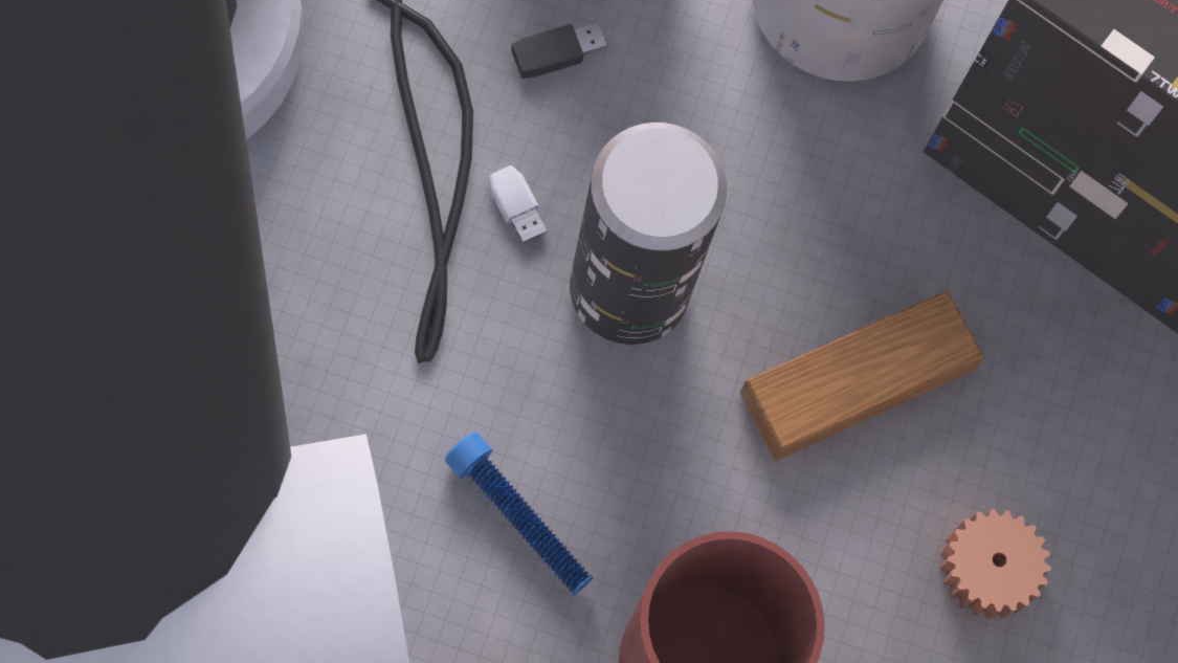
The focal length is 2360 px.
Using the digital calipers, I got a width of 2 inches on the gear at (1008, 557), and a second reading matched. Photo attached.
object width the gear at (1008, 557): 2 inches
